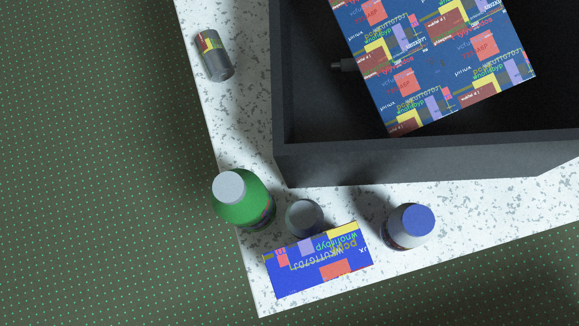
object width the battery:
1.2in
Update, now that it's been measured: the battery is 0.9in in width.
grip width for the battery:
0.9in
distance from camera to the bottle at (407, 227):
12.9in
